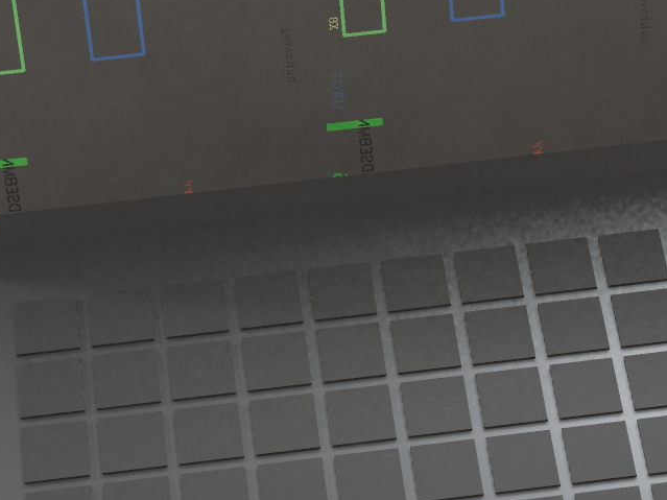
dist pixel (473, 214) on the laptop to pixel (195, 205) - 7.3 cm
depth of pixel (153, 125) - 74.8 cm
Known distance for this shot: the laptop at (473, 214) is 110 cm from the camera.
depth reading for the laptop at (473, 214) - 110 cm
